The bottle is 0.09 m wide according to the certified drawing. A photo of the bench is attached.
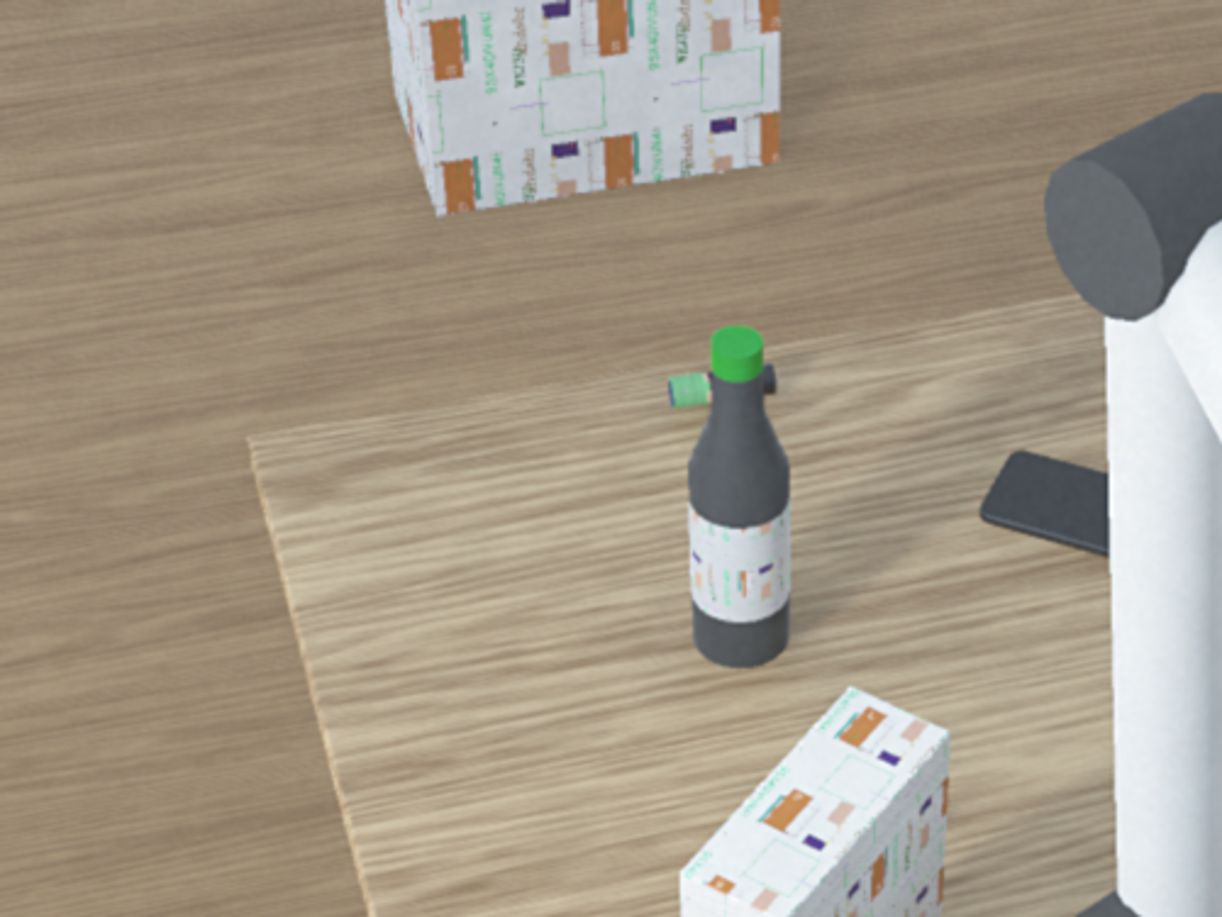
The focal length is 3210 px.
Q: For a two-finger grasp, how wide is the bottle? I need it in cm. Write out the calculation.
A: True size = 9.0 cm (from the question)
No estimate is needed, so the answer is 9.0 cm.
